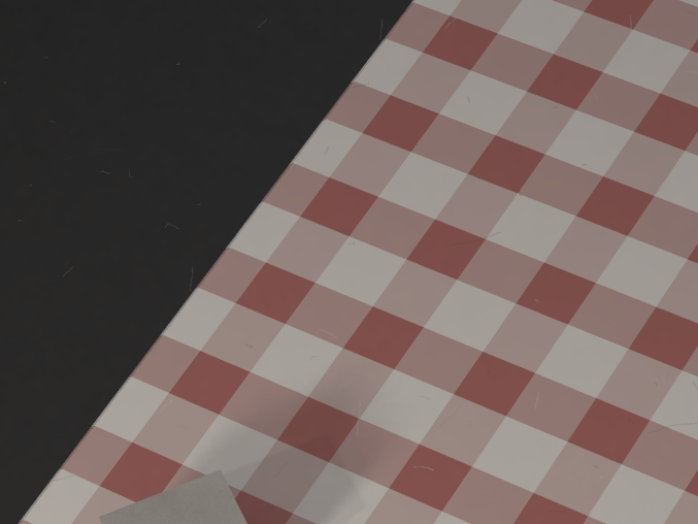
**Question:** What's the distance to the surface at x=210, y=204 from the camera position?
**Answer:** Roughly 2.59 m.

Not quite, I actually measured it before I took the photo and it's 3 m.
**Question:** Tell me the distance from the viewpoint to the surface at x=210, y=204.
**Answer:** 3 m.

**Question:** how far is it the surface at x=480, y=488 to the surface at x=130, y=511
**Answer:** Roughly 0.16 m.

